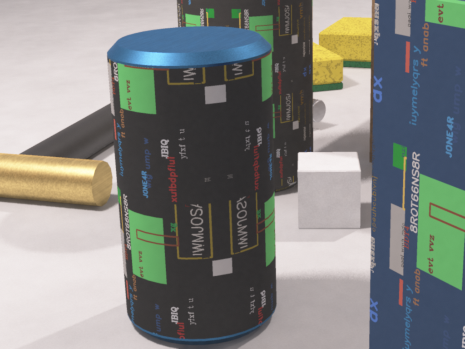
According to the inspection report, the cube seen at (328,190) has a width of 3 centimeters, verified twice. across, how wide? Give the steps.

Actual size = 3.0 cm (from the question)
There's nothing to calculate: the width is 3.0 cm.
